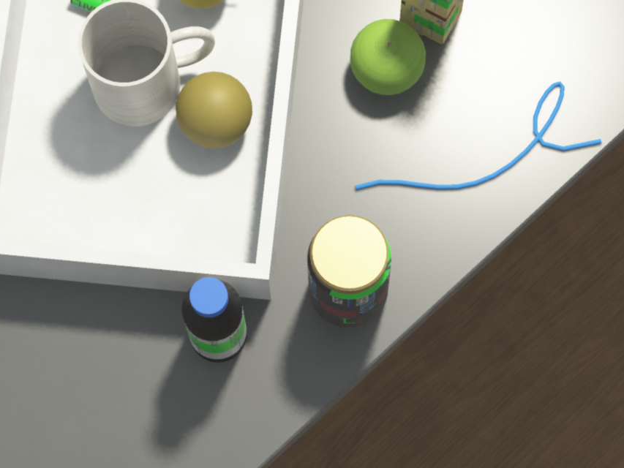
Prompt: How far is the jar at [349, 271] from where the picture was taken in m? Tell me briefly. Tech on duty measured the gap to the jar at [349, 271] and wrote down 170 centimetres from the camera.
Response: 1.7m, going by the figure you gave.

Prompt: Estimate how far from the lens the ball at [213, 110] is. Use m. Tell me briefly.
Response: 1.81m from the camera.

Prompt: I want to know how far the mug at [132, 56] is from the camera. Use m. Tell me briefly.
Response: That's 1.88m.

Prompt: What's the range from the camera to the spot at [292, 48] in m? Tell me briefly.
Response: The depth is 1.81m.

